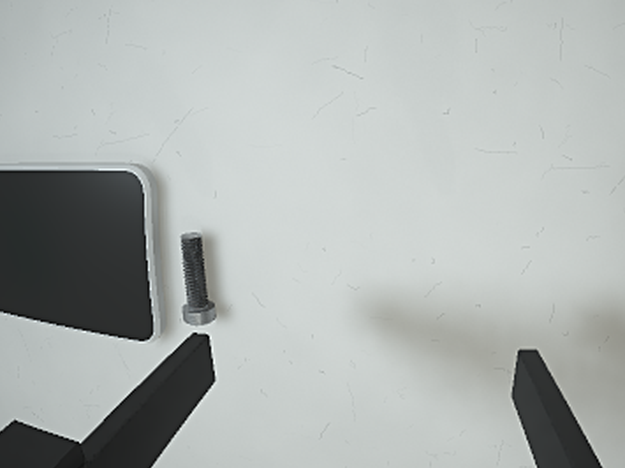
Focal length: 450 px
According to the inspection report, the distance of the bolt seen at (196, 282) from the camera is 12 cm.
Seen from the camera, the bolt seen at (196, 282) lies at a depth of 12 cm.
